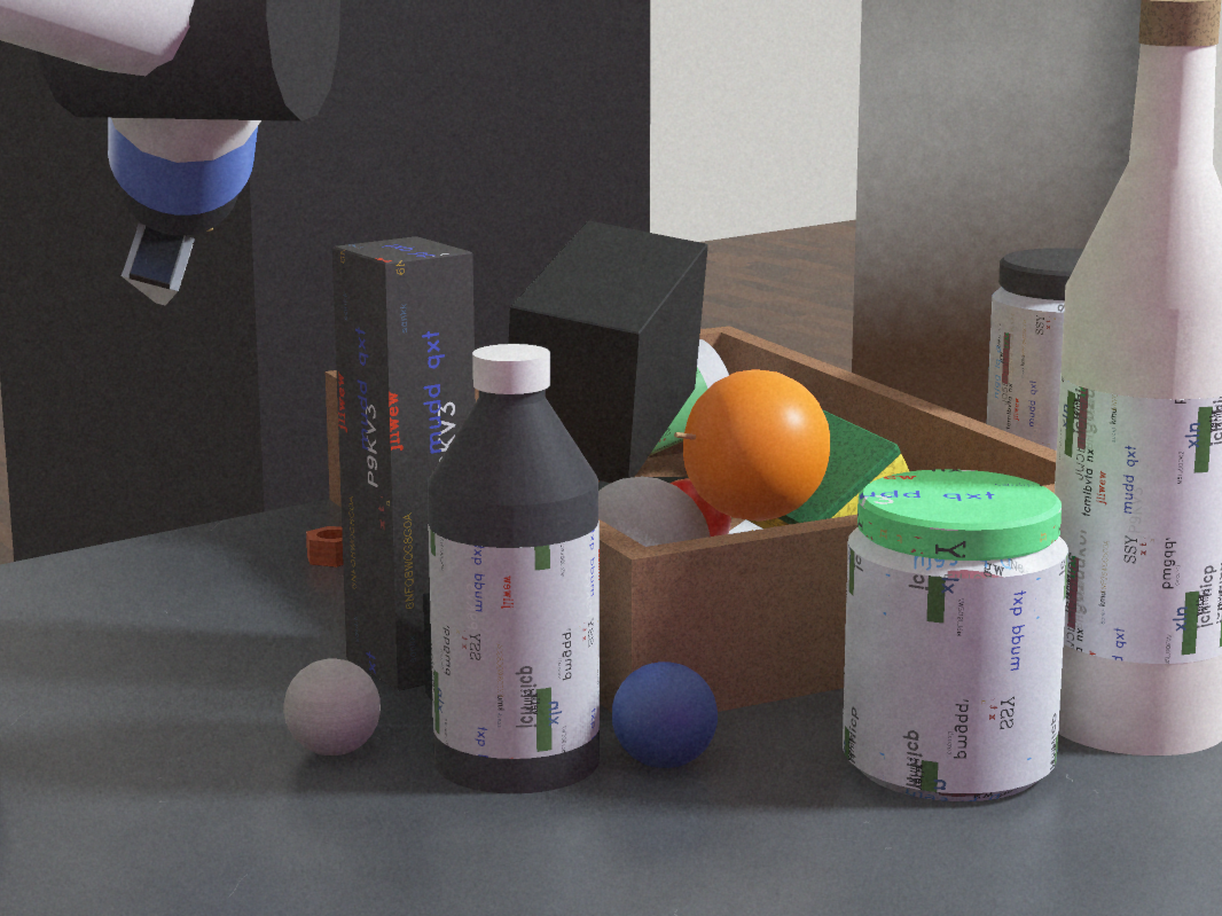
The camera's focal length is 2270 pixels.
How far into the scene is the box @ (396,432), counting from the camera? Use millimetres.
approximately 975 mm
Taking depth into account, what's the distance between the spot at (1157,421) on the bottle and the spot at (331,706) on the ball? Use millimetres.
approximately 346 mm
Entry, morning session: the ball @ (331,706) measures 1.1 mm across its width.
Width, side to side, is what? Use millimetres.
1.1 mm can't be right. It looks like about 39 mm.
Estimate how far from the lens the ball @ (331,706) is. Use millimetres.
approximately 916 mm
